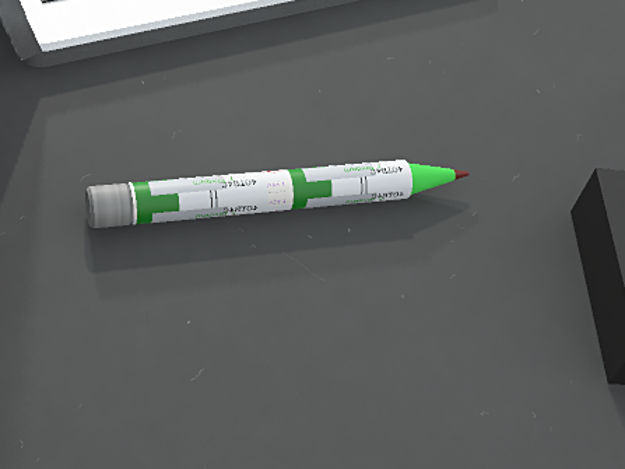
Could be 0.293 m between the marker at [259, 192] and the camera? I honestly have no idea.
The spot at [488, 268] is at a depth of 0.405 m.
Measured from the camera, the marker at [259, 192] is 0.39 m away.
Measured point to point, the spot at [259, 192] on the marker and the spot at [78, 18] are 0.102 m apart.
